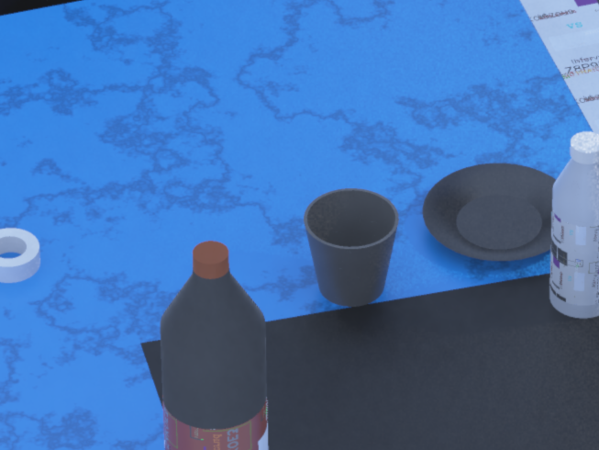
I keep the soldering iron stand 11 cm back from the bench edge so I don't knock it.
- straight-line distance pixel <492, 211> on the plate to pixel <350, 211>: 16 cm
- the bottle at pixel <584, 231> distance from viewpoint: 443 cm
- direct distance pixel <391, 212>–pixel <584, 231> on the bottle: 18 cm
